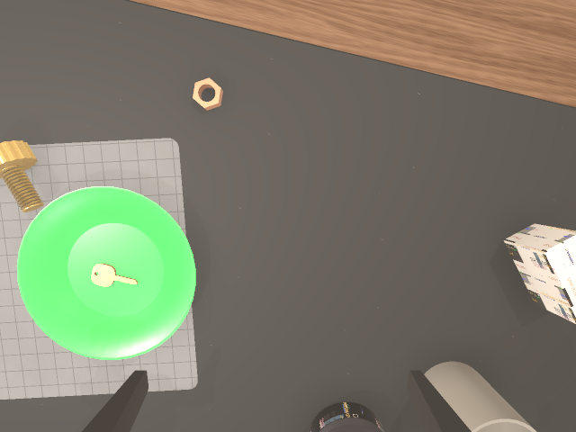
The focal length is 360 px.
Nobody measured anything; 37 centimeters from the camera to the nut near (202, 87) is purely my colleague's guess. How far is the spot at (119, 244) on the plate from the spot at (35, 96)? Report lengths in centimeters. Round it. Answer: About 17 centimeters apart.
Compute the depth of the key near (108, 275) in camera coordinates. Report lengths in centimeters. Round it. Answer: The depth is 38 centimeters.
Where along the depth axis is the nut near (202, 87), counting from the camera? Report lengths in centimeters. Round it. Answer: The nut near (202, 87) sits about 36 centimeters away.
